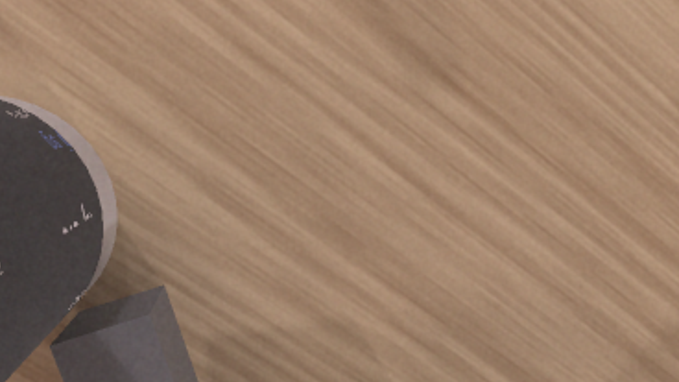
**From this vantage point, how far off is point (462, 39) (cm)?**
15.6 centimeters

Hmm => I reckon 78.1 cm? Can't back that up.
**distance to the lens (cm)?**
15.6 centimeters

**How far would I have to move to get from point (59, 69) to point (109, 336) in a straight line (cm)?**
5.8 centimeters

